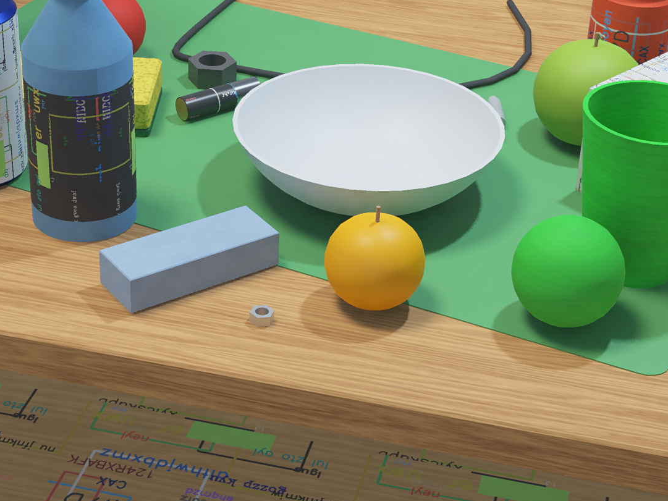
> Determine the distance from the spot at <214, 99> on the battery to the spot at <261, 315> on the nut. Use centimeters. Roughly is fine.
27
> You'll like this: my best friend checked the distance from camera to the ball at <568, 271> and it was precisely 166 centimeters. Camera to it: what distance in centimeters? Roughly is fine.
166
